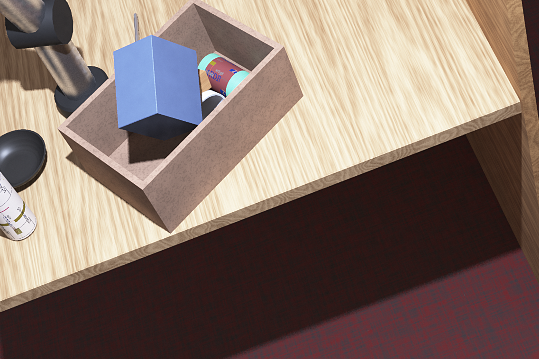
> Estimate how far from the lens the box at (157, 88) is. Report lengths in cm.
approximately 167 cm
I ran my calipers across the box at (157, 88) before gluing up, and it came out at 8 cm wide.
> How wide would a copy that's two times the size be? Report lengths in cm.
16 cm
